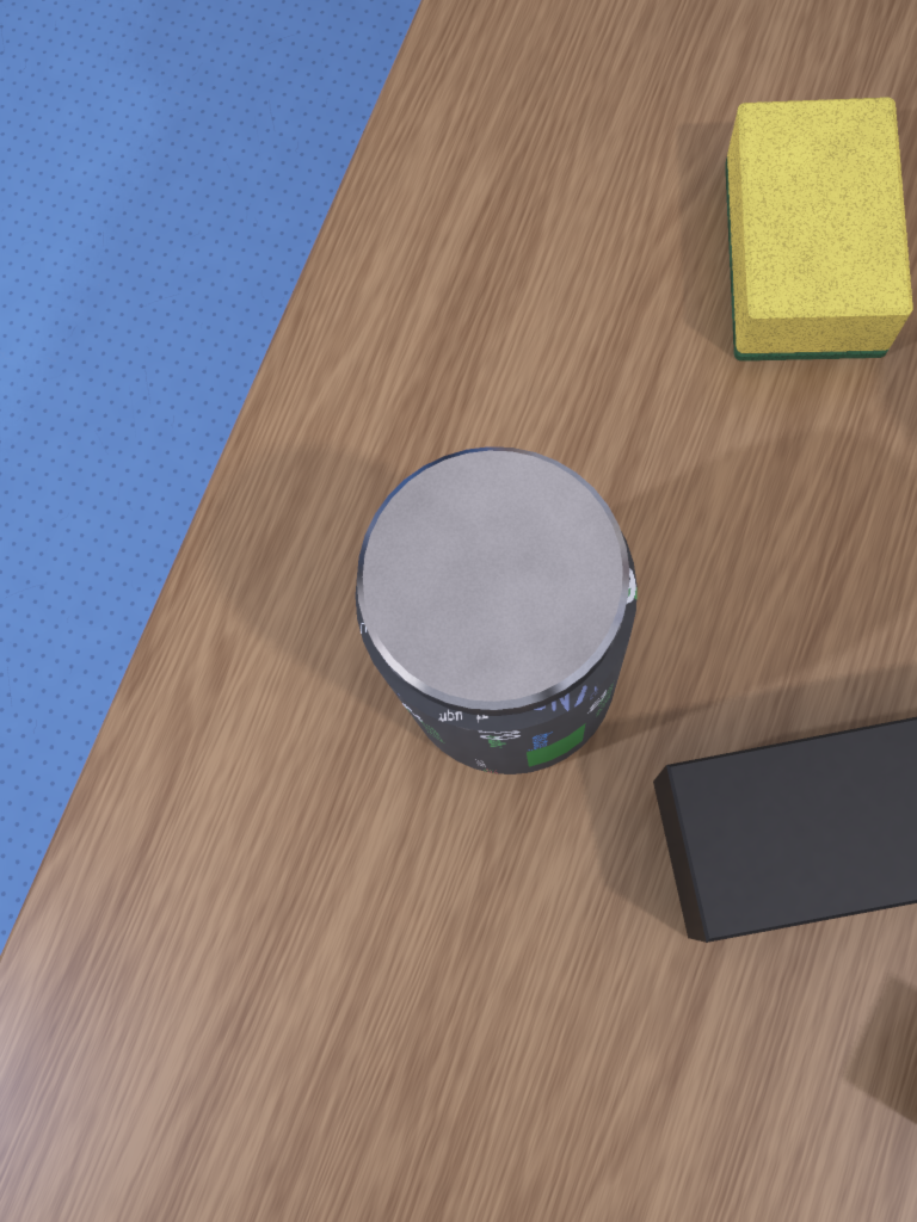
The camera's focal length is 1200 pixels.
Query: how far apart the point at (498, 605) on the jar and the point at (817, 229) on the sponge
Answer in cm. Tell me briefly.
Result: Close to 23 centimetres.
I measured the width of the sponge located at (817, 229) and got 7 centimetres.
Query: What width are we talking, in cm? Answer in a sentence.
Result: The answer is 7 centimetres.
